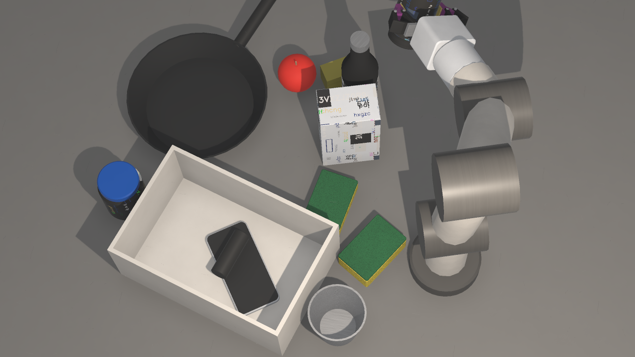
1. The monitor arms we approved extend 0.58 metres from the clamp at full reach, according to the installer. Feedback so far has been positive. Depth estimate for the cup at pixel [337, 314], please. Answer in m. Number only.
1.94
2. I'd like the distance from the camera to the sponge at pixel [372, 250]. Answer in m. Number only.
1.94
